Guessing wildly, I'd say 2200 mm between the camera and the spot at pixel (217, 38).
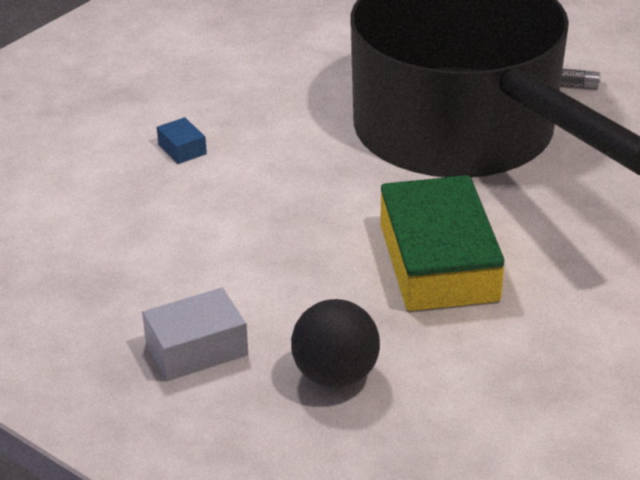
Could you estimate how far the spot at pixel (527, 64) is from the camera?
1012 mm
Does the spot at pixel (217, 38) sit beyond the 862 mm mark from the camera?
yes
